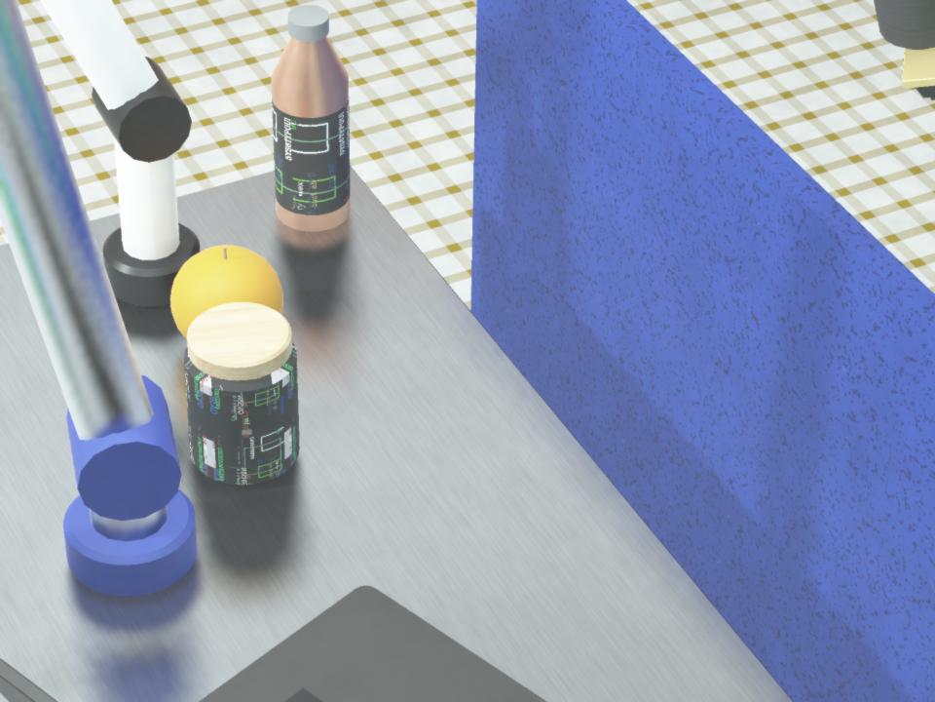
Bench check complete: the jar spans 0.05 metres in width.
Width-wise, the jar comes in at 0.05 metres.
